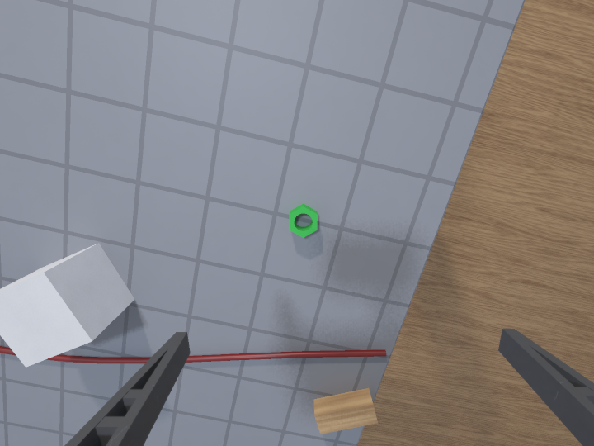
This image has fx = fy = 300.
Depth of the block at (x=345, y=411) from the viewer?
about 245 mm

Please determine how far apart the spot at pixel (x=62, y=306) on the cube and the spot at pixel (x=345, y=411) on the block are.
about 216 mm

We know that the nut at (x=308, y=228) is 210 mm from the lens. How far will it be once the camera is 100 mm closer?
110 mm

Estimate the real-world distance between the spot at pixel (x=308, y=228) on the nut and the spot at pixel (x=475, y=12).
about 164 mm

